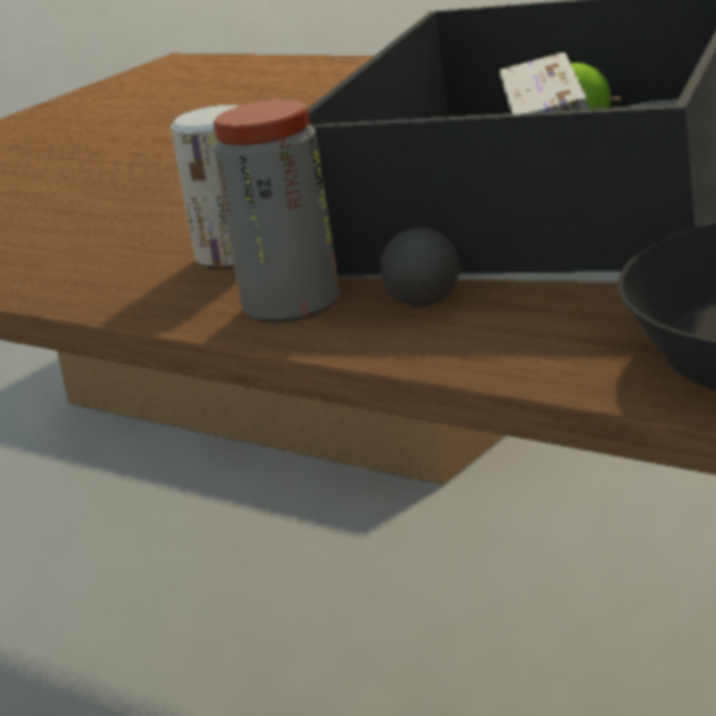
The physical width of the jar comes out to 71 mm.
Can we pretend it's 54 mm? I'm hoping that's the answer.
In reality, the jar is 71 mm wide.
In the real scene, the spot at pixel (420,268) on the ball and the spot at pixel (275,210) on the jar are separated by 110 mm, point to point.
